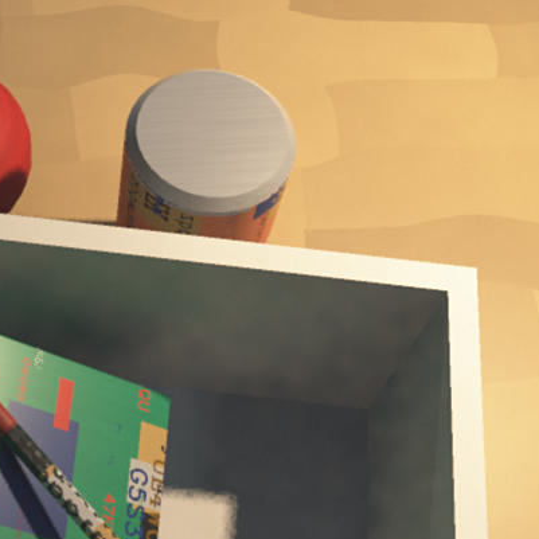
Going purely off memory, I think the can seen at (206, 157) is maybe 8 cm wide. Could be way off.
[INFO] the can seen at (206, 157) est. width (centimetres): 6.4
